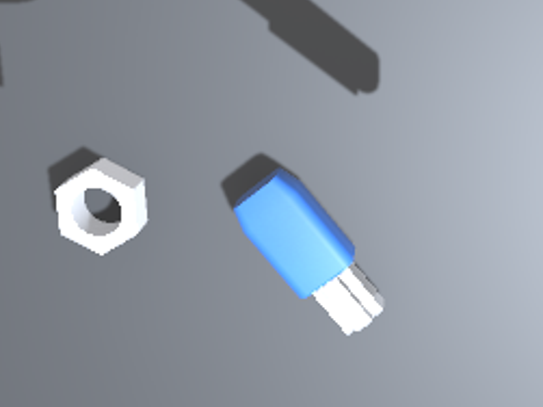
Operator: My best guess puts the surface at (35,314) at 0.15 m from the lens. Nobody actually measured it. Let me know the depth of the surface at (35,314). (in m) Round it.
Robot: about 0.28 m
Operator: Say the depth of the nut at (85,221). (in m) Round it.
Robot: about 0.26 m
